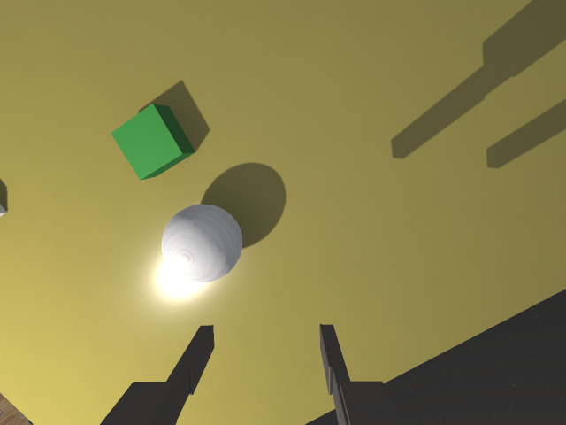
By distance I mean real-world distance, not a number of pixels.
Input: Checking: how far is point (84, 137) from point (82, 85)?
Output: 4.7 centimeters
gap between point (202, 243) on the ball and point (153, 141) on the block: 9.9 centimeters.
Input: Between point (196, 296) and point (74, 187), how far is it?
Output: 16.6 centimeters
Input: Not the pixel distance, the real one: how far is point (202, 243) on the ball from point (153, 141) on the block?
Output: 9.9 centimeters
